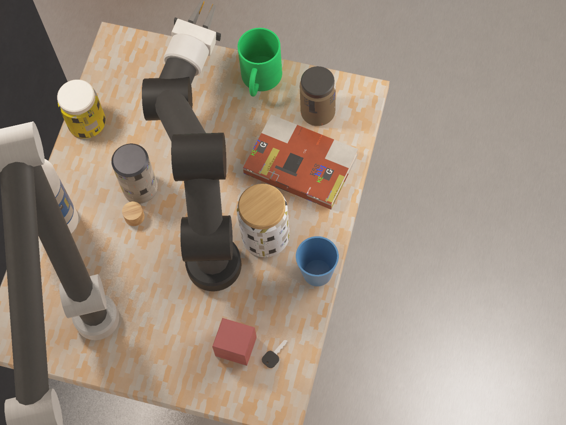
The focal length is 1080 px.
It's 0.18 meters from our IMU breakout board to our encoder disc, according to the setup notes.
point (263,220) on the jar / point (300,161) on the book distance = 0.21 meters
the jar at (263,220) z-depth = 1.83 meters
